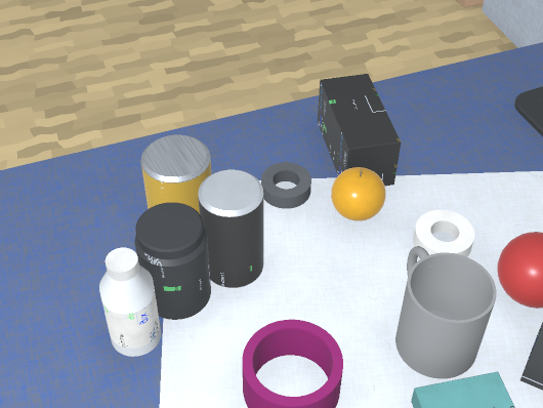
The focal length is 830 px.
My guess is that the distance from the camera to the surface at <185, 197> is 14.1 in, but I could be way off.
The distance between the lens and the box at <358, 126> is 38.4 in.
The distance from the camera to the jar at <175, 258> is 31.3 in.
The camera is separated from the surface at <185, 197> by 34.5 in.
